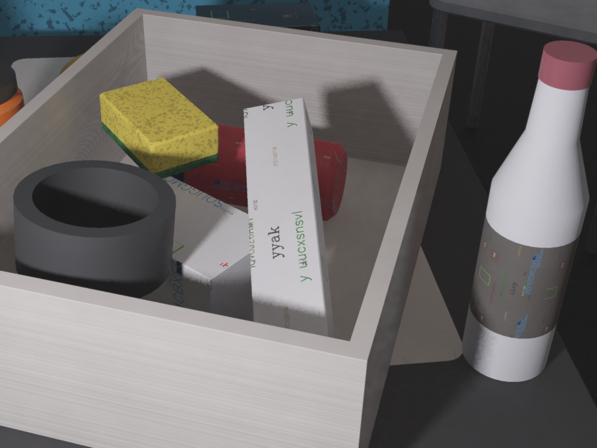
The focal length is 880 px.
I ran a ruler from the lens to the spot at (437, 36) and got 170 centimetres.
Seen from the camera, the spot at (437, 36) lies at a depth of 170 centimetres.
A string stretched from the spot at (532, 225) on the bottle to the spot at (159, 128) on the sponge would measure 28.4 centimetres.
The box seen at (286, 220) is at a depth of 56.7 centimetres.
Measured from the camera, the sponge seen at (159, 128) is 65.7 centimetres away.
